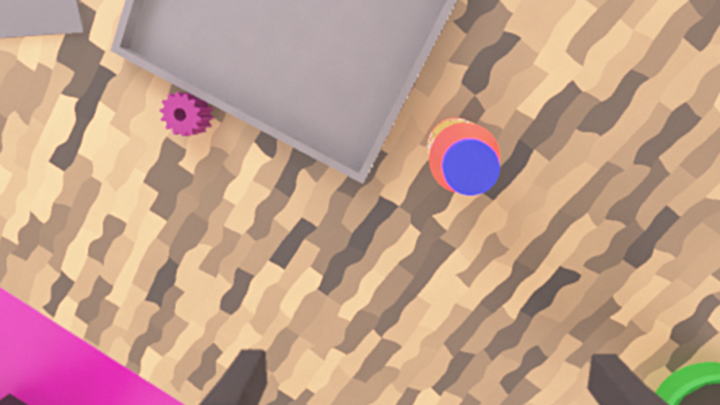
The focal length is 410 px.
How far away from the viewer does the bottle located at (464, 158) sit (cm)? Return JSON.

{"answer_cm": 21.9}

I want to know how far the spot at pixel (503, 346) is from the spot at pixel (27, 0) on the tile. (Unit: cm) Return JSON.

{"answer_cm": 50.3}

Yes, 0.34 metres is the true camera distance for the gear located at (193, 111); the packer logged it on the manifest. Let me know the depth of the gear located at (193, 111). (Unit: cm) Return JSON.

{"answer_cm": 34}

